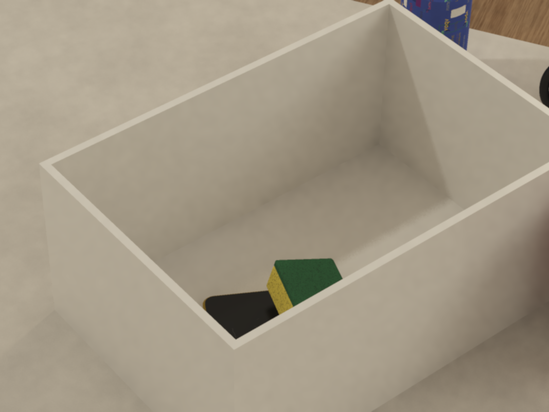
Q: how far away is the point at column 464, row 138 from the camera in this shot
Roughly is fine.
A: Its depth is about 153 cm.
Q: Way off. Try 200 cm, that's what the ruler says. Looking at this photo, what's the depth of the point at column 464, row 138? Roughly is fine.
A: It's 200 cm, as stated.
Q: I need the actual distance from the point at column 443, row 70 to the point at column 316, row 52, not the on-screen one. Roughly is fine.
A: Straight line: 15 cm.
